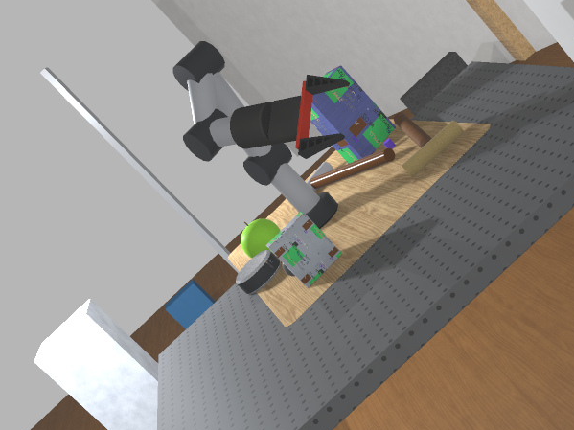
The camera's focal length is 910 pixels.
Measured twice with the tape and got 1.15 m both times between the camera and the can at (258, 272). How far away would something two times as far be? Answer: 2.3 m.
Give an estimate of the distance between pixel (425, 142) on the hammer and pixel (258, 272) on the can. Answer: Roughly 0.27 m.
